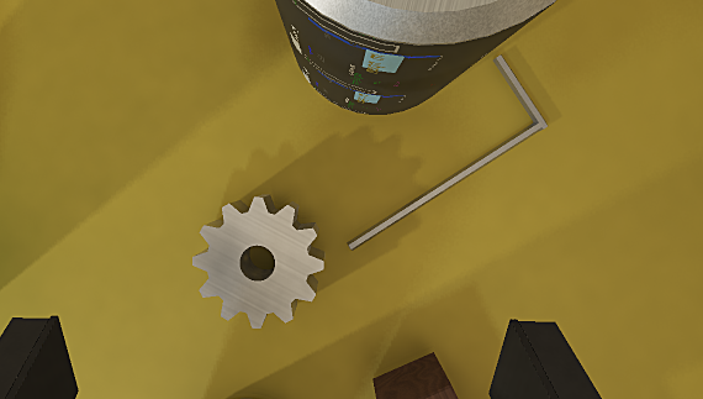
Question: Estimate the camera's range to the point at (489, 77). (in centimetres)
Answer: 20.9 centimetres

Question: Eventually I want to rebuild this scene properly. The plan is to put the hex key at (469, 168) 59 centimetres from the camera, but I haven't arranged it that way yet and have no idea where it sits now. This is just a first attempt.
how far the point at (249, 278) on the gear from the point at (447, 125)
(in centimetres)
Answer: 9.4 centimetres

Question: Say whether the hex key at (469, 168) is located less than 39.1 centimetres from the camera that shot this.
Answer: yes

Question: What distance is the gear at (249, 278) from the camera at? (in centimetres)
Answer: 18.9 centimetres

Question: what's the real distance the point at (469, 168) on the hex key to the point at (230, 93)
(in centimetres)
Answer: 9.6 centimetres

